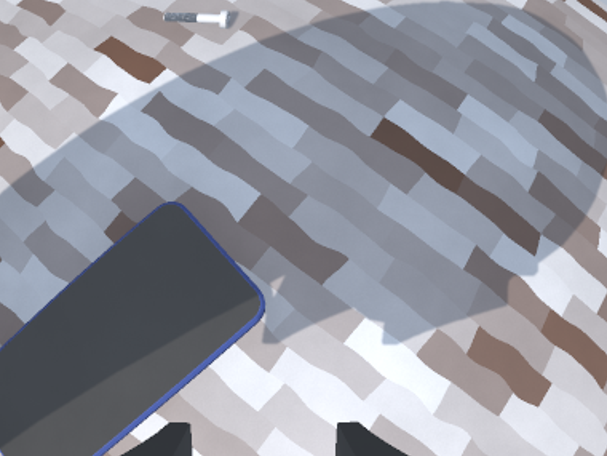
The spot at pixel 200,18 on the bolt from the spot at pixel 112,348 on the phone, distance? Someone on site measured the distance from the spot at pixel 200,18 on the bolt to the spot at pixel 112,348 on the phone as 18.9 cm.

18.9 cm.

